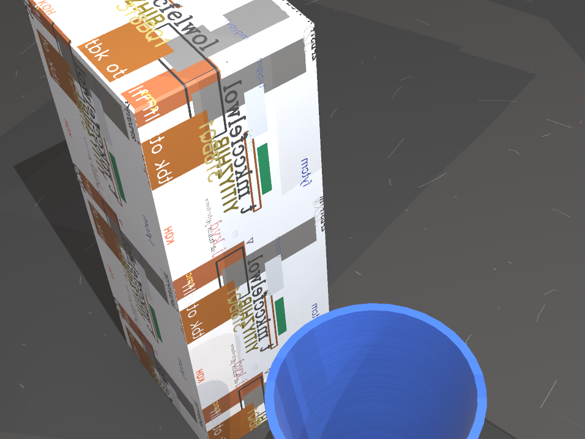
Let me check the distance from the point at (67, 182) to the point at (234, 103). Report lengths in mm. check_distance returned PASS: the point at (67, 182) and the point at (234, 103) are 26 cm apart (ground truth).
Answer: 260 millimeters
